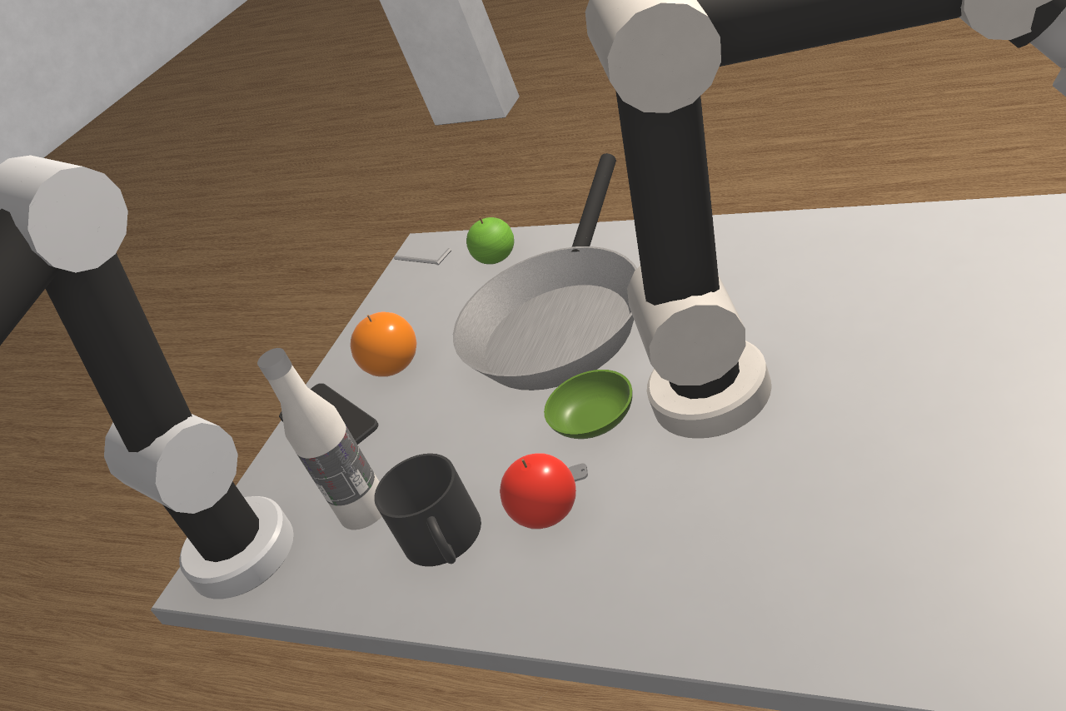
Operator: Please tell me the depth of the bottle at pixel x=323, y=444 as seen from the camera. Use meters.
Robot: Approx. 1.3 metres
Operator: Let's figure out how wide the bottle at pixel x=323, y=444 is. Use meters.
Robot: Approx. 0.06 metres
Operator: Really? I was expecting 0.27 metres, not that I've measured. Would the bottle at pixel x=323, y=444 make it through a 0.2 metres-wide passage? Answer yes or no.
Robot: Yes
